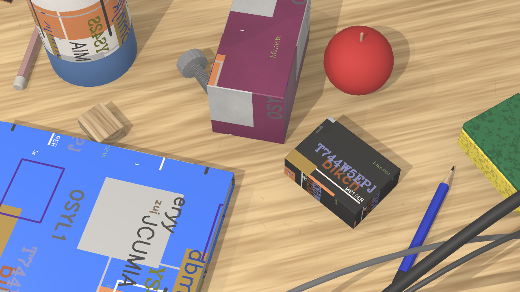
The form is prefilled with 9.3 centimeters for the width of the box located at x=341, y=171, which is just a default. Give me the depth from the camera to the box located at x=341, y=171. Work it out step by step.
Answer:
Physical size ≈ 8.7 cm
Edge pixels: (303, 139), (379, 201)
Apparent size = √((379 − 303)² + (201 − 139)²) = 98 px
Focal length ≈ 850 px
Distance from the camera = focal length × physical size ÷ apparent size = 850 × 8.7 ÷ 98 = 75.5 cm
